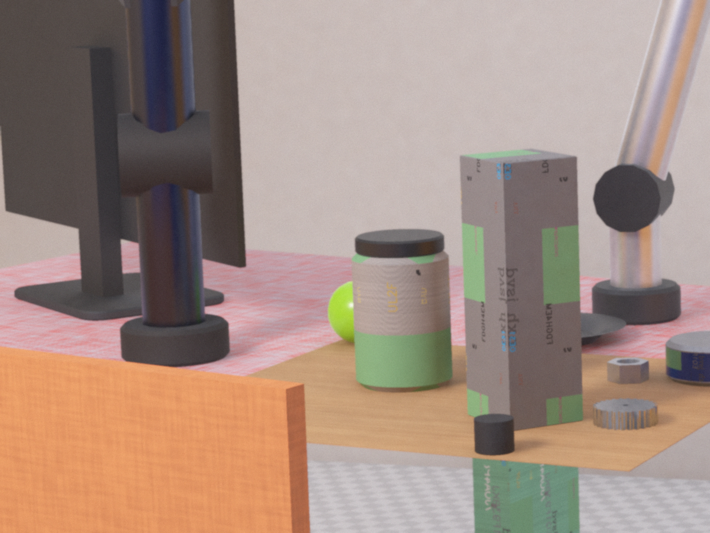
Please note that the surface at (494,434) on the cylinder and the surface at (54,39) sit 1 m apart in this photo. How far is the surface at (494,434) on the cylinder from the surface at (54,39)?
1 m
